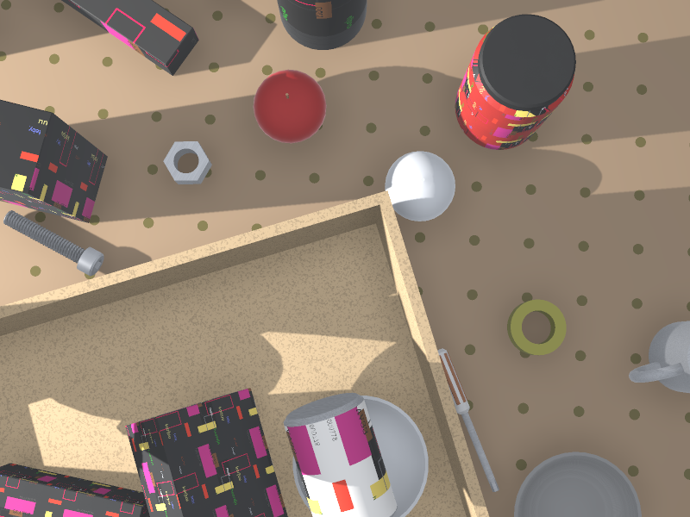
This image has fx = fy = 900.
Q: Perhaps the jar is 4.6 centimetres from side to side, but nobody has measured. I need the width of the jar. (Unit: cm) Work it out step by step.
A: Distance ≈ 76.3 cm
Edge pixels: (471, 60), (558, 104)
Span in the image = √((558 - 471)² + (104 - 60)²) = 97 px
Physical span = distance × span in the image / focal length = 76.3 × 97 / 900 = 8.2 cm
